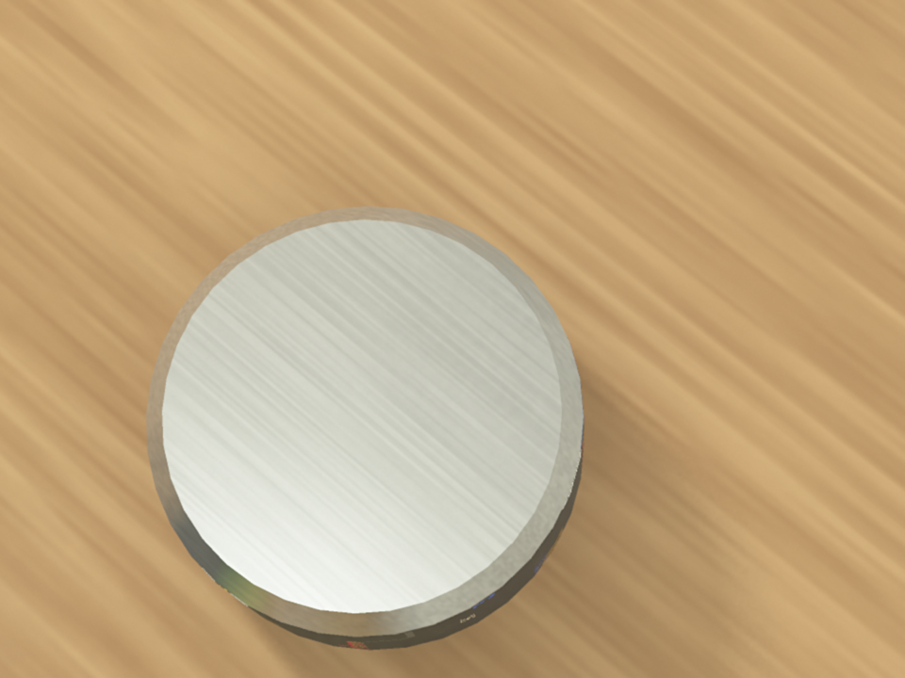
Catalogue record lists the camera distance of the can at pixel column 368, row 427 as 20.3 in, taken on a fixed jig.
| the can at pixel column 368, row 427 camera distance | 20.3 in |
